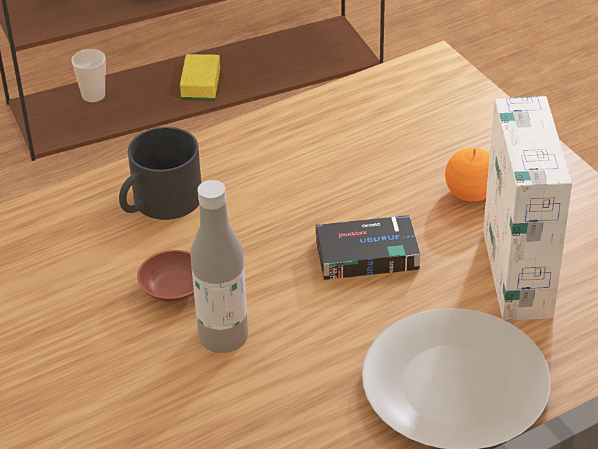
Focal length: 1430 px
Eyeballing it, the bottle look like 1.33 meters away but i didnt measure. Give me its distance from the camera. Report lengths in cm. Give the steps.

Real span ≈ 5.8 cm
Edge pixels: (192, 268), (243, 264)
Apparent span = sqrt((243 - 192)^2 + (268 - 264)^2) = 51 px
Distance = focal length * real span / apparent span = 1430 * 5.8 / 51 = 162.6 cm
